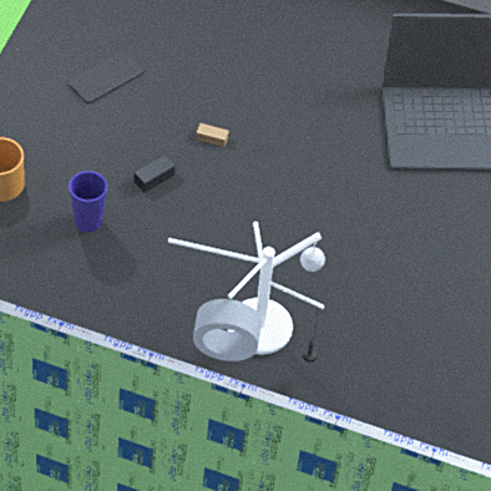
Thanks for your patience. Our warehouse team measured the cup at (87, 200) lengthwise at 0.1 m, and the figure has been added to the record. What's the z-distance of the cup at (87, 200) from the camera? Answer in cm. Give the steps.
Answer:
True span = 10.0 cm, as given
Edge pixels: (85, 171), (94, 230)
Span in the image = sqrt((94 - 85)**2 + (230 - 171)**2) = 60 px
Focal length ~ 2000 px
Depth = focal length * true span / span in the image = 2000 * 10.0 / 60 = 333.3 cm
